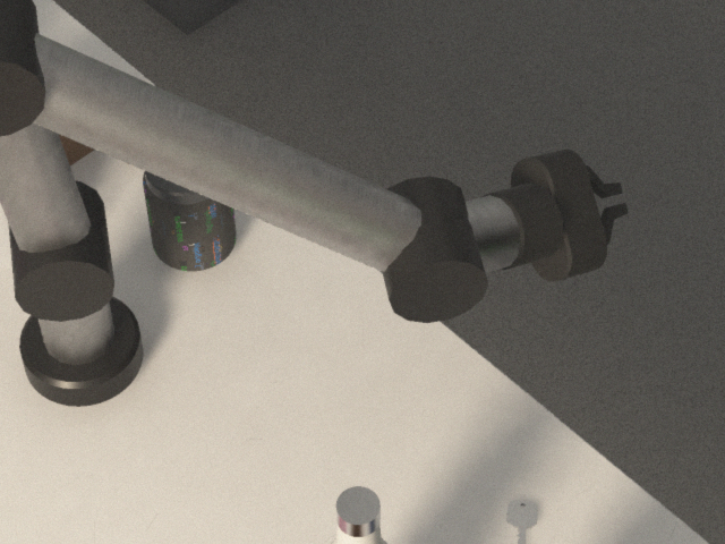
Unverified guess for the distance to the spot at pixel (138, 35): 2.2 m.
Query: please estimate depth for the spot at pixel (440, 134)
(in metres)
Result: Around 2.7 m.
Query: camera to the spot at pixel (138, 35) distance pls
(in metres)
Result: Around 2.8 m.
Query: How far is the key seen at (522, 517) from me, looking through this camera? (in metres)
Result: Around 1.5 m.
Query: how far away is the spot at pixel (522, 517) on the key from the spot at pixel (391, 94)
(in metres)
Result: Around 1.3 m.
